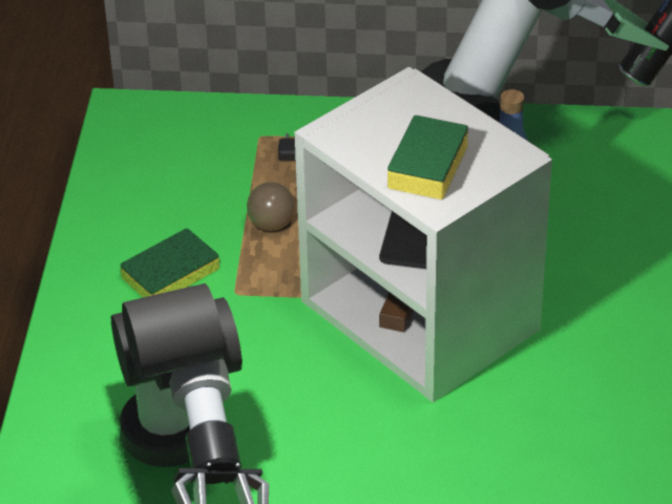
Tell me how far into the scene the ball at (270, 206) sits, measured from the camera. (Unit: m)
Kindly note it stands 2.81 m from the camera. 2.81 m.
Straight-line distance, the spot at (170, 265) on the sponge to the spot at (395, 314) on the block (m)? 0.32 m.
